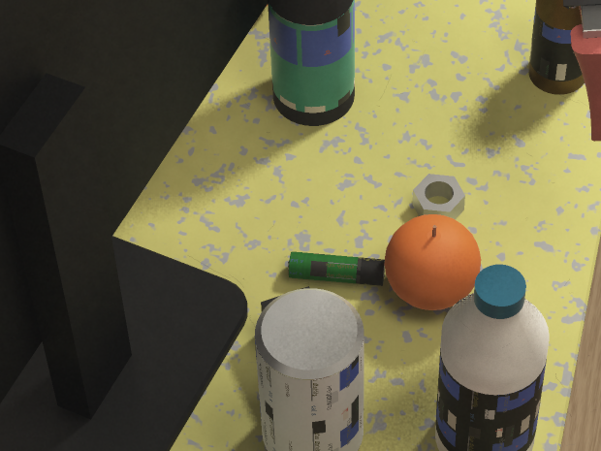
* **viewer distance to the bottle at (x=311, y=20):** 131.5 cm
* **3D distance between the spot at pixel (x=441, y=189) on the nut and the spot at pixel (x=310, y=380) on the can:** 26.8 cm
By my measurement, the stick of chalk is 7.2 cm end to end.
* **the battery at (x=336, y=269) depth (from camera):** 130.6 cm
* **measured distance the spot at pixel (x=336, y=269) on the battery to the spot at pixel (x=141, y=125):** 17.7 cm
